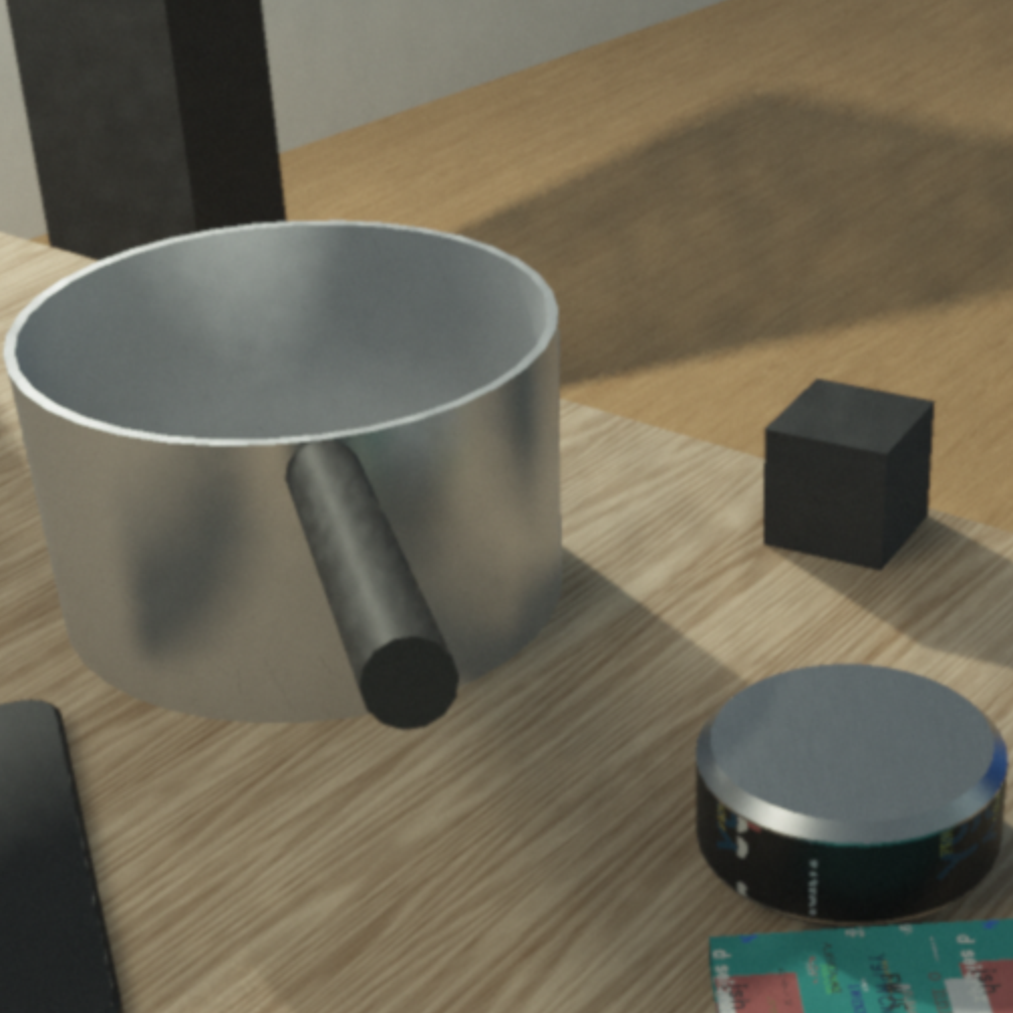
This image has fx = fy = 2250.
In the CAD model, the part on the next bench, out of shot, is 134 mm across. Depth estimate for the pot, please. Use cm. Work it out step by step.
Real size ≈ 15.9 cm
Endpoints: (33, 481), (558, 472)
Size in pixels = √((558 − 33)² + (481 − 472)²) = 525 px
Distance from the camera = focal length × real size / size in pixels = 2250 × 15.9 / 525 = 68.1 cm
